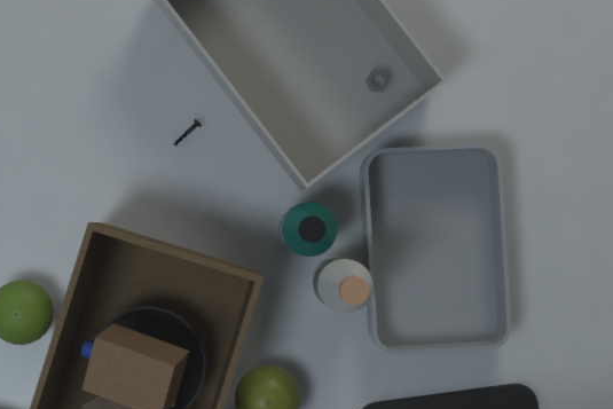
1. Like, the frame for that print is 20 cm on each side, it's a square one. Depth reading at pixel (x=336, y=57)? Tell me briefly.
Close to 159 cm.
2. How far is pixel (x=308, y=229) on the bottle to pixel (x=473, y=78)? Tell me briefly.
About 31 cm.
